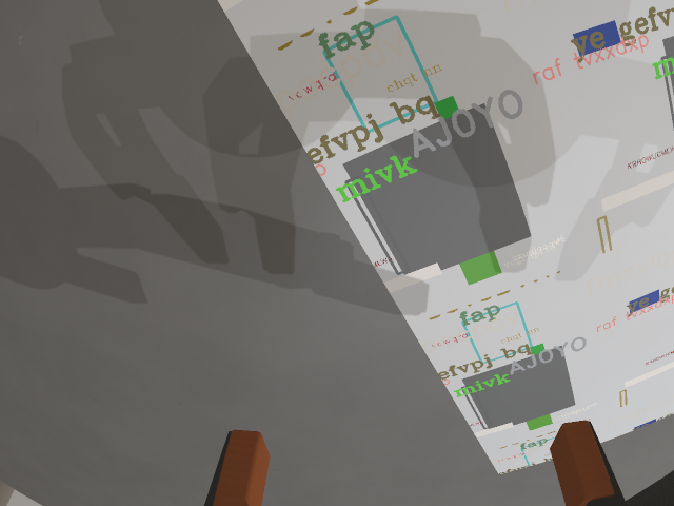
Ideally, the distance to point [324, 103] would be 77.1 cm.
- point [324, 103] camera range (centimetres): 12.4
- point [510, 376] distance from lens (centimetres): 18.1
